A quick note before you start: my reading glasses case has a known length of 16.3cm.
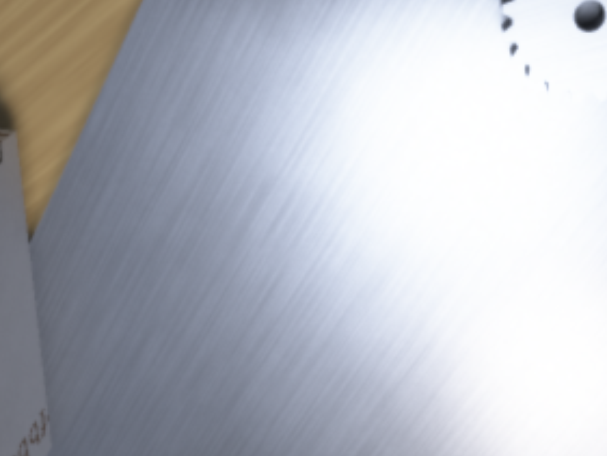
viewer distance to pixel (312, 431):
23.5cm
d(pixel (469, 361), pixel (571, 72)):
7.7cm
